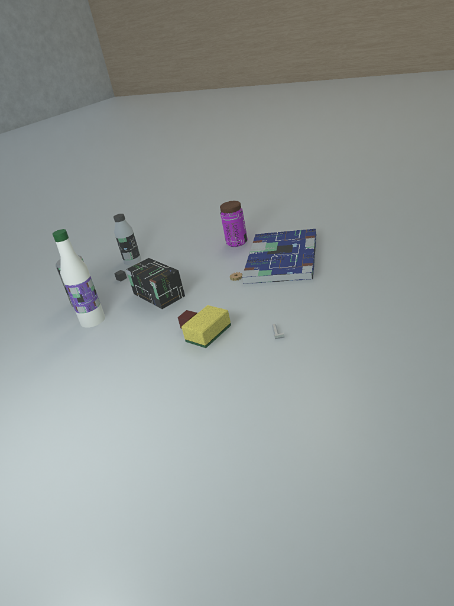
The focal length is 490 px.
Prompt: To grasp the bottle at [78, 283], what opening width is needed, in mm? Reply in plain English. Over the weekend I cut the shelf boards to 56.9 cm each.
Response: 58 millimetres wide.

